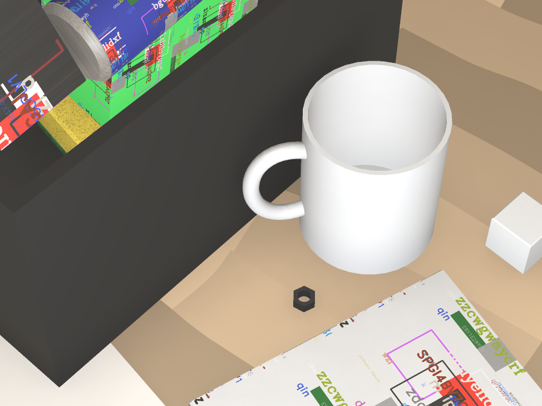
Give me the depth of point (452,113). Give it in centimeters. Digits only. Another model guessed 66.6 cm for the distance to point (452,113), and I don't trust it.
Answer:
89.1
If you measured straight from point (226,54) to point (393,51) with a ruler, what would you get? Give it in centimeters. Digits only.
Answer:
19.1
